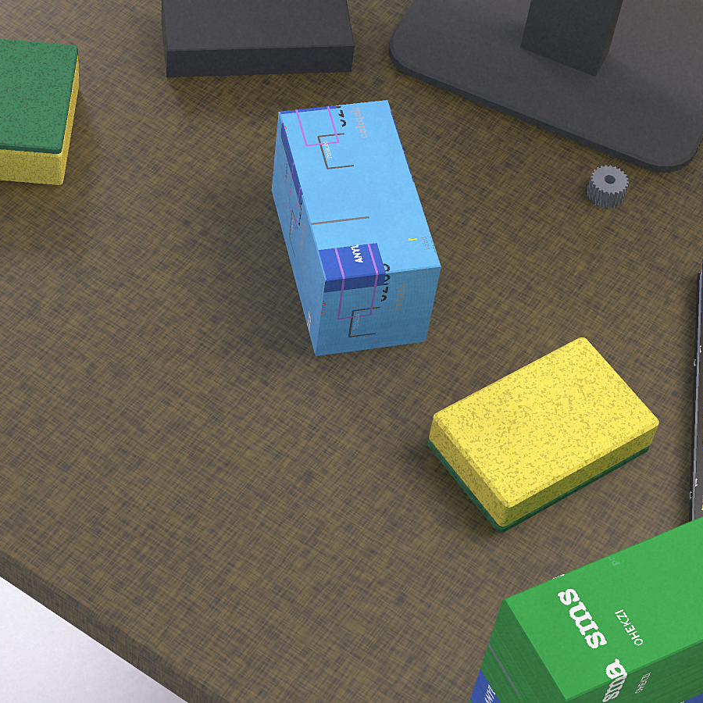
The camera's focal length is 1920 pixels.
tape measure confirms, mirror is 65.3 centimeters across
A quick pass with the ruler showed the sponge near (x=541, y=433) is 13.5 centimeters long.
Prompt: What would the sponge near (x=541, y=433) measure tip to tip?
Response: 13.5 centimeters

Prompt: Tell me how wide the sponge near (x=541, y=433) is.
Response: Around 9 centimeters

